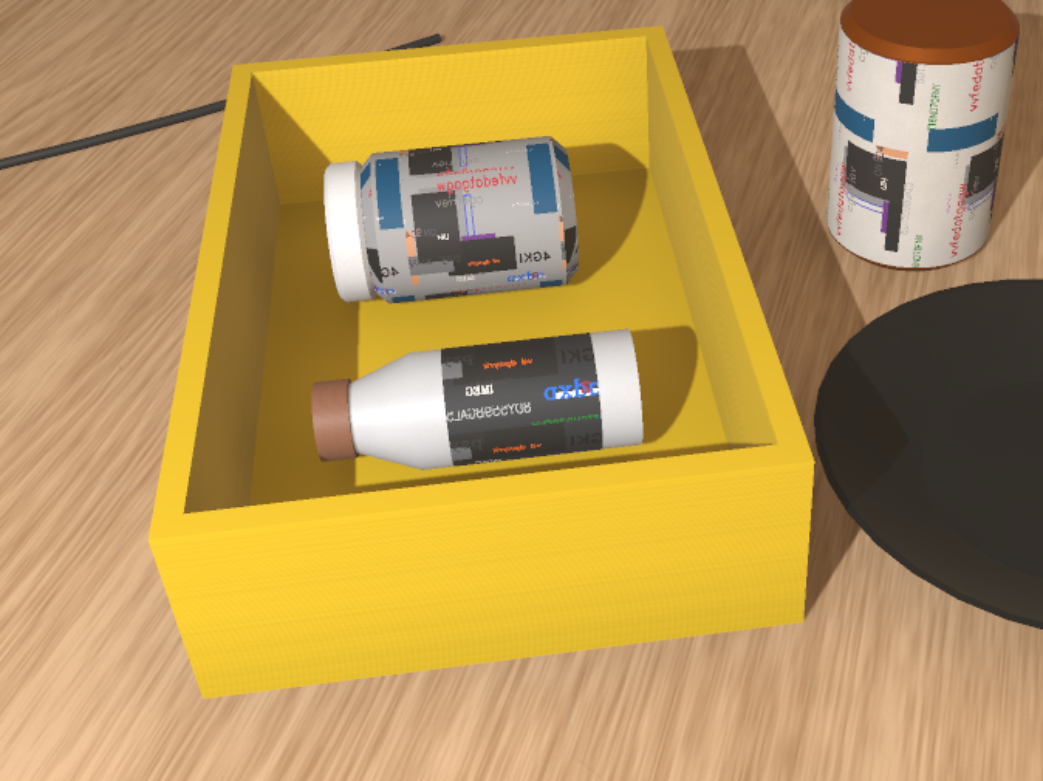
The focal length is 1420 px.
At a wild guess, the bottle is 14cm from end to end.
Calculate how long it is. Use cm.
11.9
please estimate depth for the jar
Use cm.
58.2
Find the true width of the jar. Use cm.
6.3
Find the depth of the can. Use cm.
58.2
